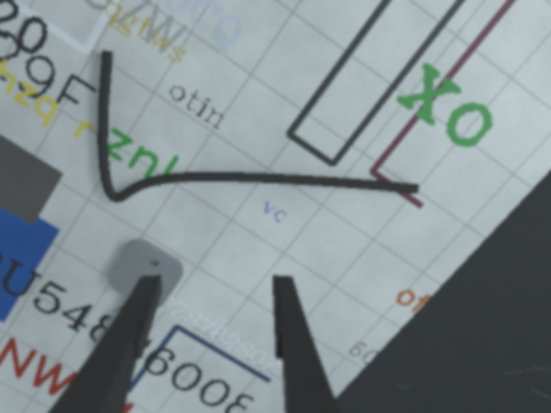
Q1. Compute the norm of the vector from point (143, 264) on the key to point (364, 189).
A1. About 9.3 centimeters

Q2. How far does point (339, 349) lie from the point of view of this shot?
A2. About 23.5 centimeters

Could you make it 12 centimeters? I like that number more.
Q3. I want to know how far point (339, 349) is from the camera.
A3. About 23.5 centimeters

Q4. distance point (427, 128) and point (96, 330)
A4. About 16 centimeters

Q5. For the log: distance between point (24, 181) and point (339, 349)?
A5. About 14.7 centimeters

